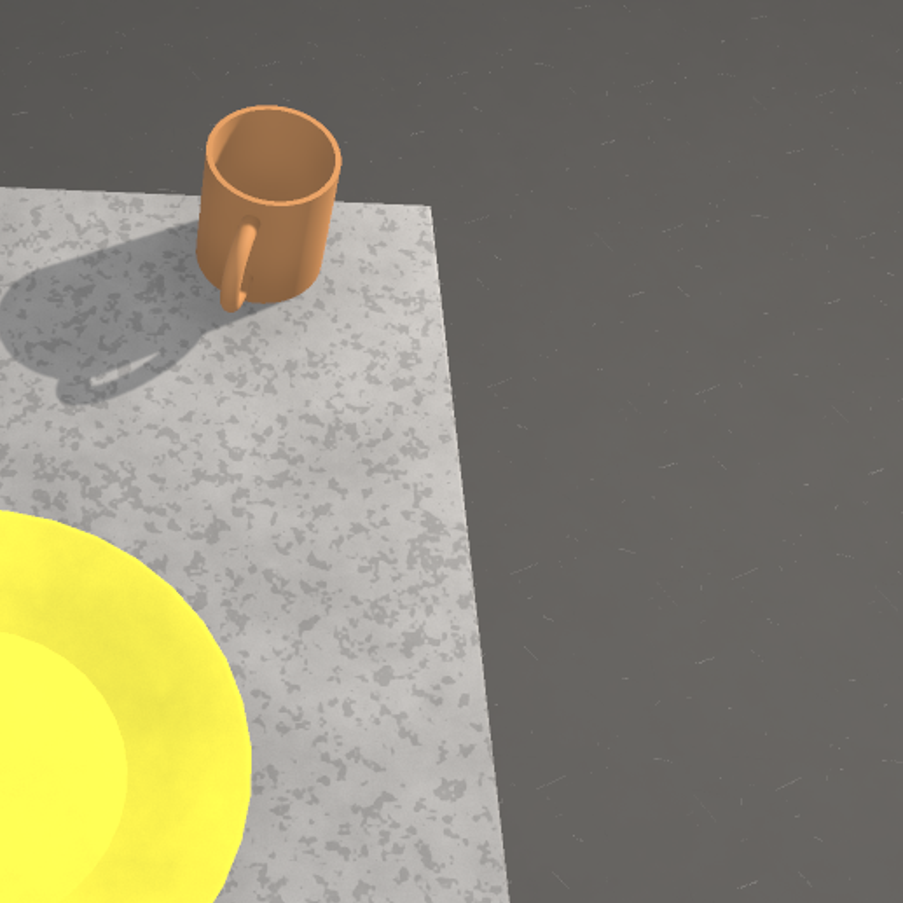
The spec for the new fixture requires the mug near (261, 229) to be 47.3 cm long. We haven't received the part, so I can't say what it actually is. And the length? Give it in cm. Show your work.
Depth ≈ 95.5 cm
Edges: (258, 302), (278, 108)
Size in the image = √((278 − 258)² + (302 − 108)²) = 195 px
Focal length ≈ 1780 px
True size = depth × size in the image / focal length = 95.5 × 195 / 1780 = 10.5 cm
